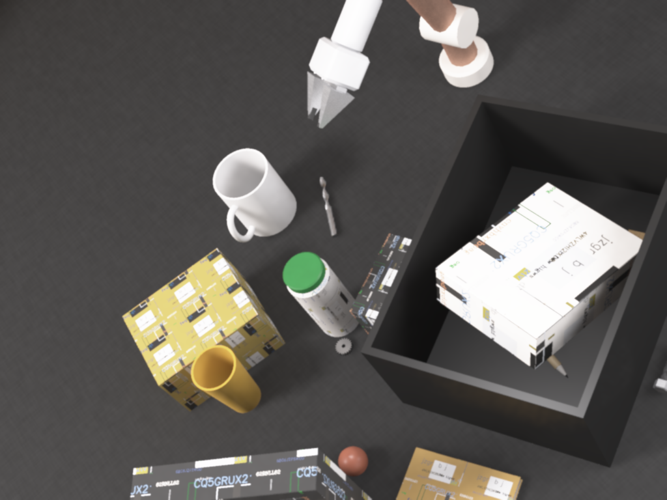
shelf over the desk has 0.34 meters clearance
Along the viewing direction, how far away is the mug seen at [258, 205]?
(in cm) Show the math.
True size ≈ 9.5 cm
Edges: (226, 202), (283, 182)
Size in pixels = √((283 - 226)² + (202 - 182)²) = 60 px
Focal length ≈ 1280 px
Depth = focal length · true size / size in pixels = 1280 · 9.5 / 60 = 202.7 cm
